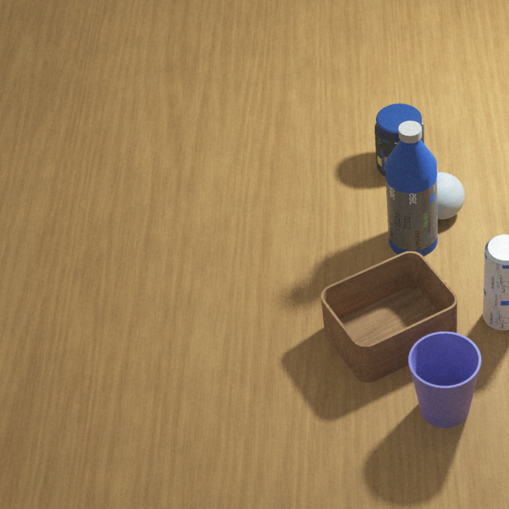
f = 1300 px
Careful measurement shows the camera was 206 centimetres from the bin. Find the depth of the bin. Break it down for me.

Distance from the camera = 206.0 cm, as given
Answer: 206.0 cm
